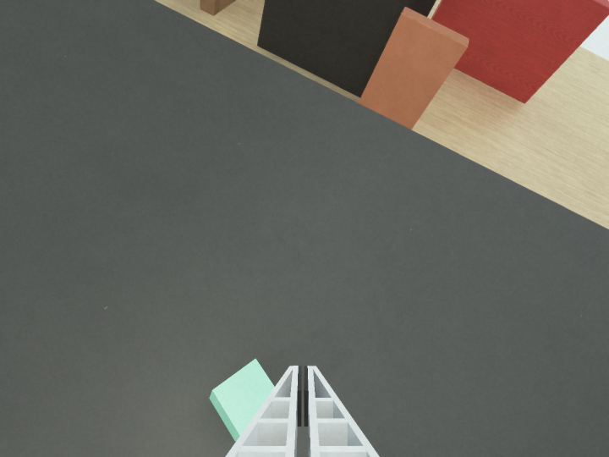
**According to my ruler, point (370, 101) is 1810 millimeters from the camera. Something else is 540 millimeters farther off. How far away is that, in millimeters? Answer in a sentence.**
Going by the figure you gave, it's 2350 millimeters.

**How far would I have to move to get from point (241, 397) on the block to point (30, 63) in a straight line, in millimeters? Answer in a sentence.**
Taking depth into account, point (241, 397) on the block and point (30, 63) are 396 millimeters apart.

